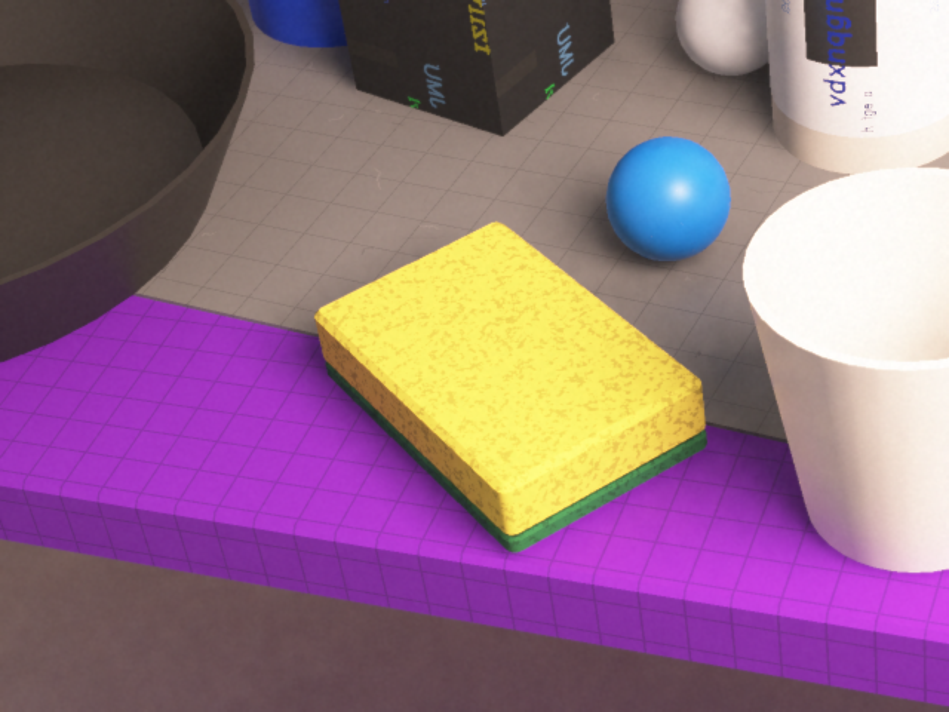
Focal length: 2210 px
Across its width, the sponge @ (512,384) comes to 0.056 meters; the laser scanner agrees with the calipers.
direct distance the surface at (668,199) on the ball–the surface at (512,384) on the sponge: 0.069 meters.
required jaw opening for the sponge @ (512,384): 0.056 meters.
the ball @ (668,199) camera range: 0.528 meters.
